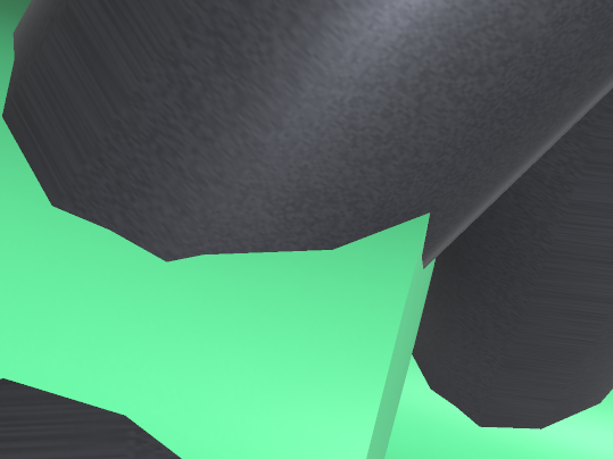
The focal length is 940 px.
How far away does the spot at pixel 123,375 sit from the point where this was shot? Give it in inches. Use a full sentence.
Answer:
The distance between the lens and the spot at pixel 123,375 is 5.6 inches.
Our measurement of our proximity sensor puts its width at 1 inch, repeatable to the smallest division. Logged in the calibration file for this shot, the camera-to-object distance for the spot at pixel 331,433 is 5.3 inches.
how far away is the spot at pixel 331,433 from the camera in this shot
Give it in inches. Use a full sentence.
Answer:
Measured from the camera, the spot at pixel 331,433 is 5.3 inches away.
